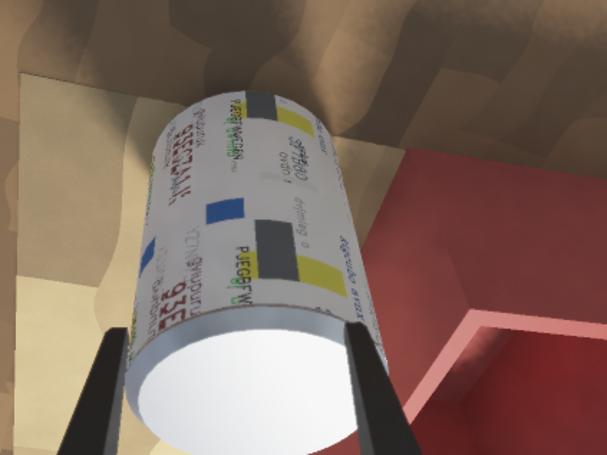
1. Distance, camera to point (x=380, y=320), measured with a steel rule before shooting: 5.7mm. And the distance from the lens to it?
About 261mm, going by the photo. Is 5.7mm a typo?
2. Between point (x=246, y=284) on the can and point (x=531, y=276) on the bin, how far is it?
Somewhere around 107mm.
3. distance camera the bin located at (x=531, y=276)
I'd say 216mm.
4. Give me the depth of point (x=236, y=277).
Point (x=236, y=277) sits about 160mm away.
